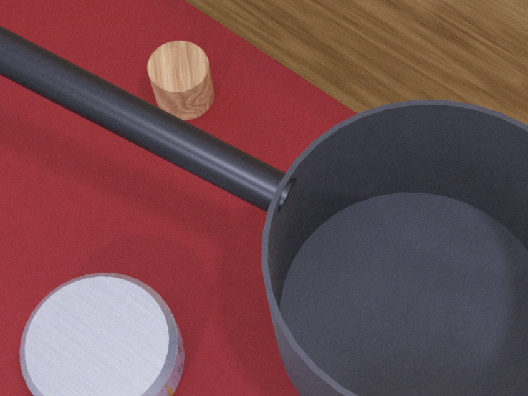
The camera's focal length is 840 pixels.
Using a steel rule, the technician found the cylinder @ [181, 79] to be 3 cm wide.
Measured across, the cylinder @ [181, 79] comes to 3 cm.
